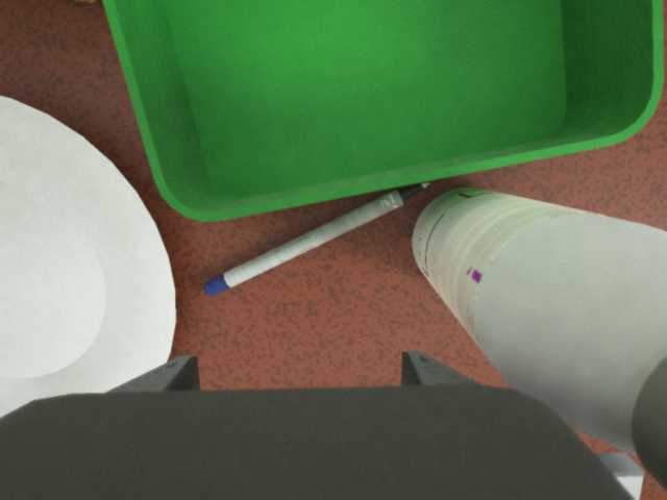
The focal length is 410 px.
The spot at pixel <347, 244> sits 18.4cm from the camera.
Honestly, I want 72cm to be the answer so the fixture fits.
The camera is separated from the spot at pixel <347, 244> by 18.4cm.
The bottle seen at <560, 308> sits 7.6cm from the camera.
